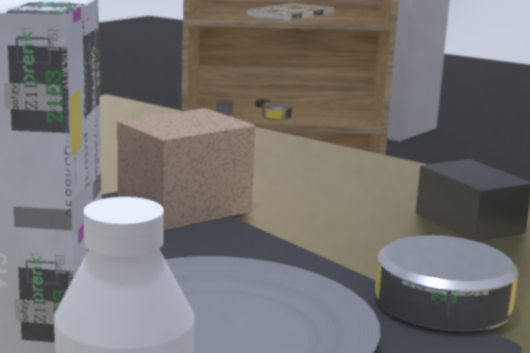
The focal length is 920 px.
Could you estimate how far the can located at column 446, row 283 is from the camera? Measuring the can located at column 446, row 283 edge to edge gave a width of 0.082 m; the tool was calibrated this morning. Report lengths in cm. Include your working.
Real span ≈ 8.2 cm (from the question)
Opposite edges: (376, 277), (515, 292)
Span in pixels = √((515 - 376)² + (292 - 277)²) = 140 px
Depth = focal length · real span / span in pixels = 920 · 8.2 / 140 = 53.9 cm
